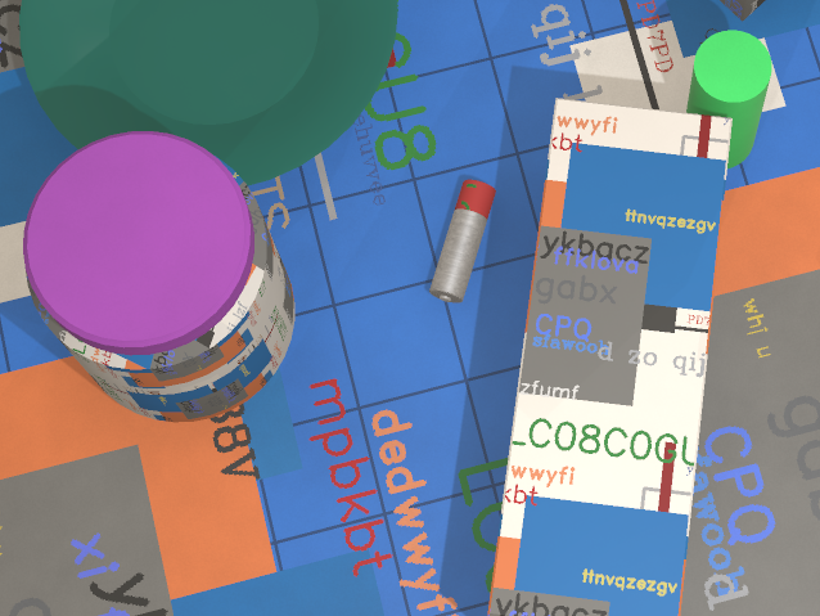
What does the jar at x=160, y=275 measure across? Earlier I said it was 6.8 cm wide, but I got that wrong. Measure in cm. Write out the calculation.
Distance ~ 77.4 cm
Endpoints: (72, 353), (252, 195)
Apparent span = sqrt((252 - 72)**2 + (353 - 195)**2) = 240 px
Focal length ~ 2100 px
Physical span = distance * apparent span / focal length = 77.4 * 240 / 2100 = 8.8 cm
